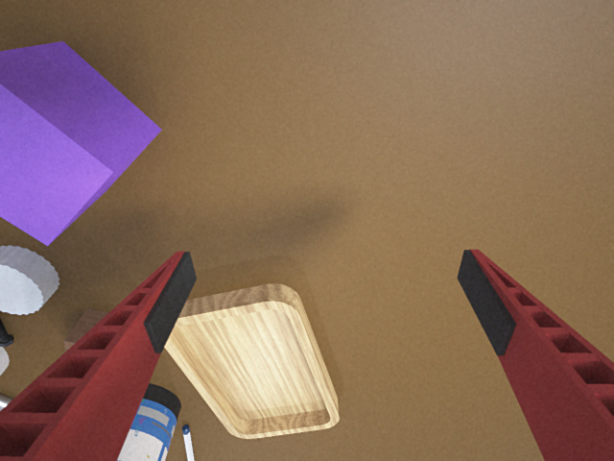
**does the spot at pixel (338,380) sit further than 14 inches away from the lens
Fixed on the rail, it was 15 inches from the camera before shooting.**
Yep

